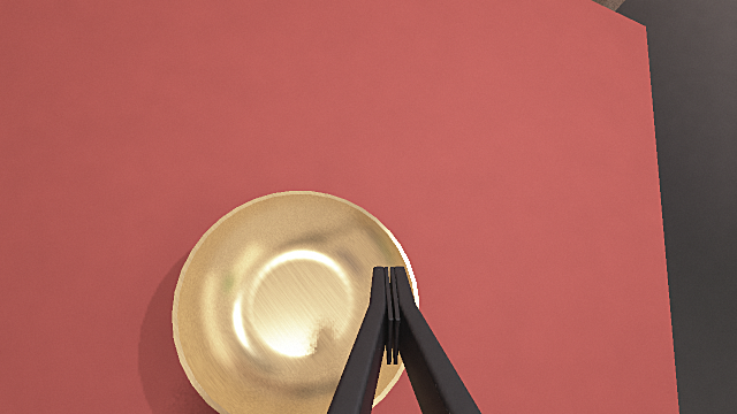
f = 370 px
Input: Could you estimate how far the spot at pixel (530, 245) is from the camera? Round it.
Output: roughly 36 cm
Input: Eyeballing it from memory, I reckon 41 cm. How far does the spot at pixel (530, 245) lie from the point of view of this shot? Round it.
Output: roughly 36 cm
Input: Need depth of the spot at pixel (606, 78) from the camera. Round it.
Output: roughly 51 cm
